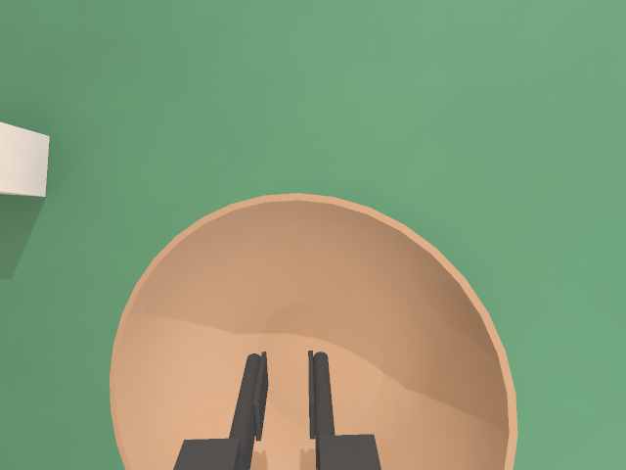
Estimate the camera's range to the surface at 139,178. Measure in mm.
255 millimetres

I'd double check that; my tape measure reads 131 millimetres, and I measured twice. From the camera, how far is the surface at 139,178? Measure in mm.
131 millimetres

